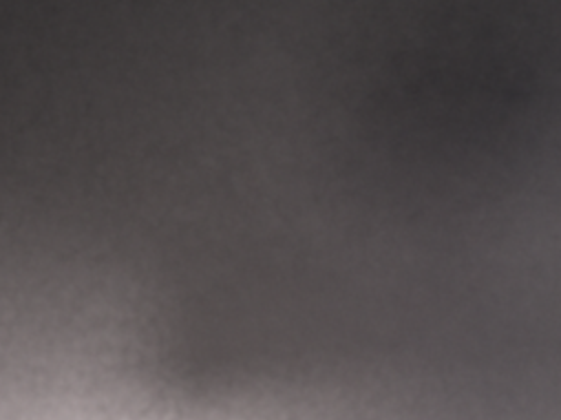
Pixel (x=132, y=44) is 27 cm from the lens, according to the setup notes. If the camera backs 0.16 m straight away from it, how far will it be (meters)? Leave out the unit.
0.43

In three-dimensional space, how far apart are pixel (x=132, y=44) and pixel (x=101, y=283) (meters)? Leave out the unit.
0.089

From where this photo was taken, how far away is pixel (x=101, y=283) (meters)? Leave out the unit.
0.241

